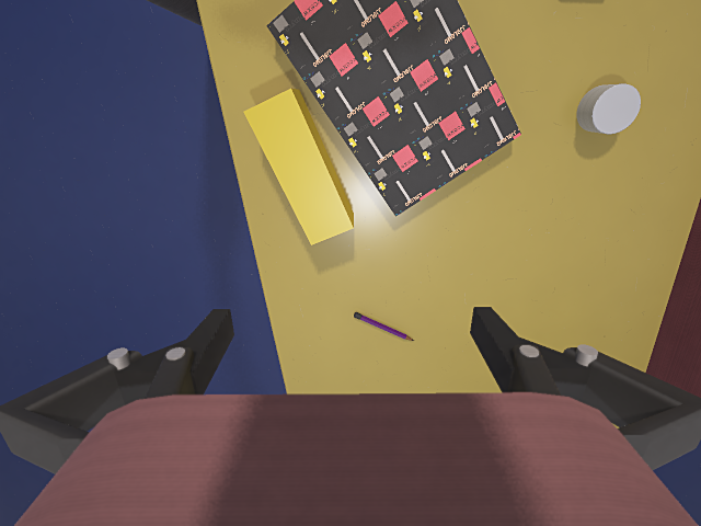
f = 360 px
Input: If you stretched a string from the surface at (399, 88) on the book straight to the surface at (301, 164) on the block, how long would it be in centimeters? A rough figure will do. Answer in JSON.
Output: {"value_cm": 12}
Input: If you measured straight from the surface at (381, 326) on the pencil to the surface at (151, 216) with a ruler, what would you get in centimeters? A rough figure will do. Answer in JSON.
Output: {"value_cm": 94}
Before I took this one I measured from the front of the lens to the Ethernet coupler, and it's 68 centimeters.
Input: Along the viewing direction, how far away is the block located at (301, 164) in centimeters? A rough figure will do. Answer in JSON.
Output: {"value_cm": 36}
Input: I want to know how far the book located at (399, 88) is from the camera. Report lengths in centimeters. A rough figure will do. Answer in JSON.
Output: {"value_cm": 36}
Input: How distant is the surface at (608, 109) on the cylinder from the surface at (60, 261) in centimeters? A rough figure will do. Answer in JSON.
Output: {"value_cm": 148}
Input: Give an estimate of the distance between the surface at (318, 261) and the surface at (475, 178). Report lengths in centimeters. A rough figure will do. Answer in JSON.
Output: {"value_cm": 22}
